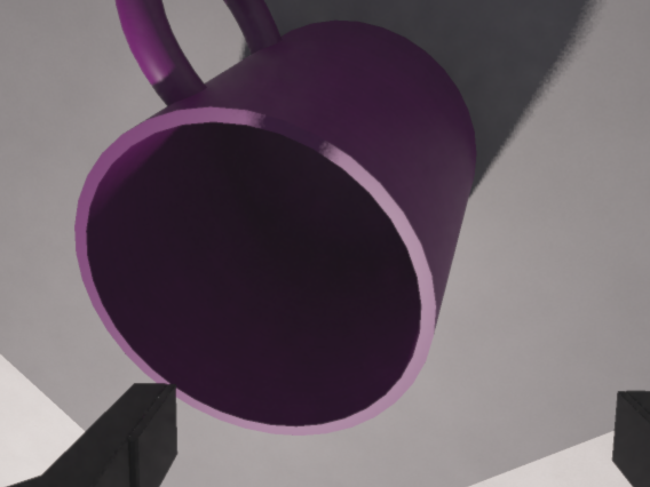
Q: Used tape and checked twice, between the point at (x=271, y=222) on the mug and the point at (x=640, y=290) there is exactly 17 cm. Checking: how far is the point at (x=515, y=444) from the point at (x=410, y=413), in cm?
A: 5.7 cm.
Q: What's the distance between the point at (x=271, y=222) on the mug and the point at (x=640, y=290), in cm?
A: 17 cm.
